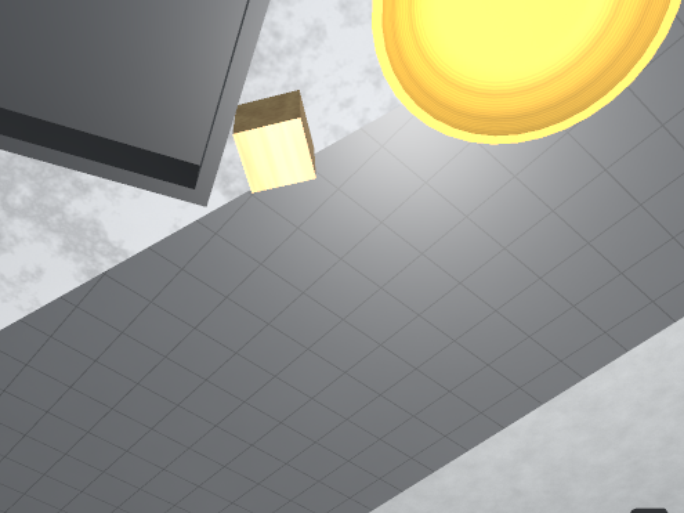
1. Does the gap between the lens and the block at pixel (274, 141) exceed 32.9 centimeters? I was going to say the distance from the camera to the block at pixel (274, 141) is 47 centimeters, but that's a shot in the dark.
No.
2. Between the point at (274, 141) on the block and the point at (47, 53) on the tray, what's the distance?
7.9 centimeters.
